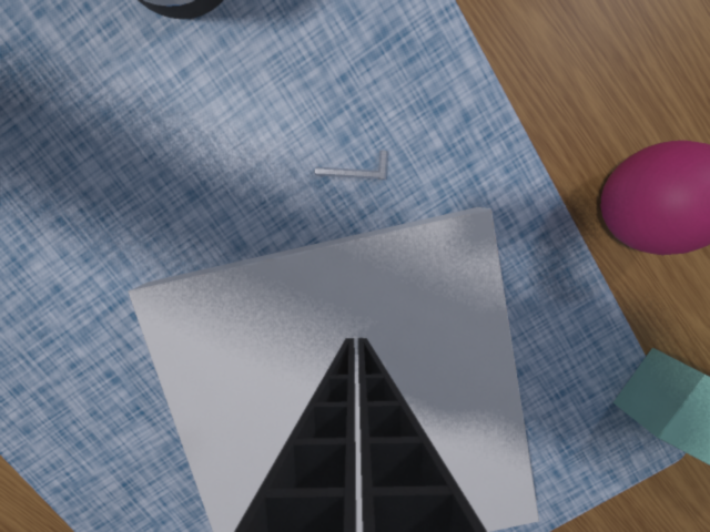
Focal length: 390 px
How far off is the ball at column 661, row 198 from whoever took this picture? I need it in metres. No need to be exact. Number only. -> 0.17
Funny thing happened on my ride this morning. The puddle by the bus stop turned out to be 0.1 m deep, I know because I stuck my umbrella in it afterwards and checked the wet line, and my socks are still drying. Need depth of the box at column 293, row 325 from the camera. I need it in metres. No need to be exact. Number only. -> 0.21
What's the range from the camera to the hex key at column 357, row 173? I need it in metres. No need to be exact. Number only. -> 0.21
